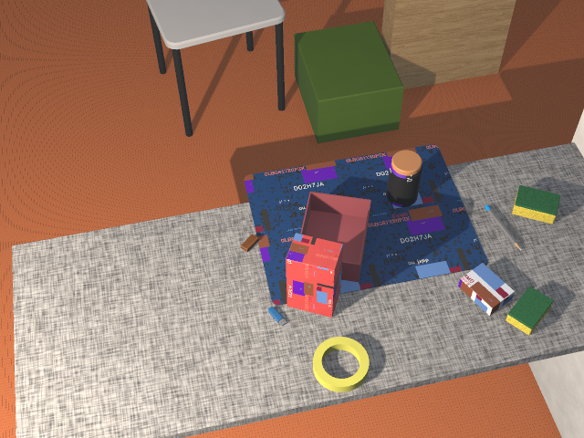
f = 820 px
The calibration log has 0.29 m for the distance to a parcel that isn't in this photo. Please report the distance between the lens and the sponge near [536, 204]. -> 1.84 m.
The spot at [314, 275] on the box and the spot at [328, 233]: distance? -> 0.25 m.
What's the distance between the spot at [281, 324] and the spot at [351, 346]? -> 0.15 m.
